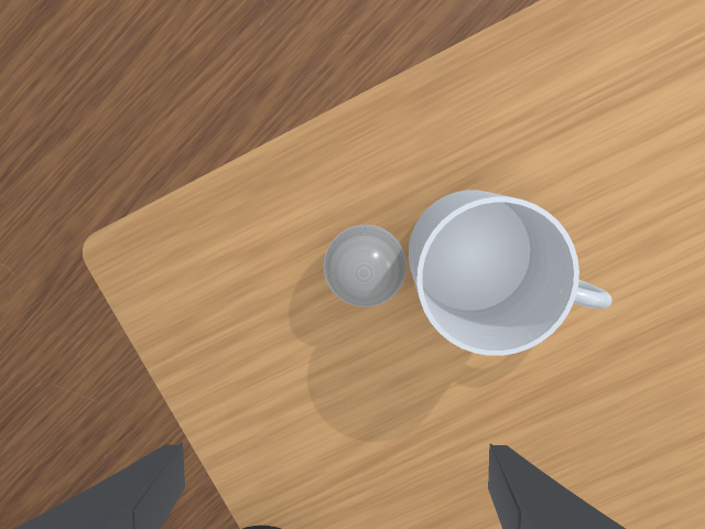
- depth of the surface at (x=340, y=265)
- Looks like 37.6 centimeters.
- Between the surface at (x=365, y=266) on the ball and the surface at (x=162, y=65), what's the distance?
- About 20.3 centimeters apart.
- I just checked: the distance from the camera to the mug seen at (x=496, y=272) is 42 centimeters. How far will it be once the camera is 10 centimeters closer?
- It works out to 32 centimeters.
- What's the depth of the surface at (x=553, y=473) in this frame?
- 44.8 centimeters from the camera.
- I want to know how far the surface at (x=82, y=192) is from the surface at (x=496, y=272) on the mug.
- I get 30.7 centimeters.
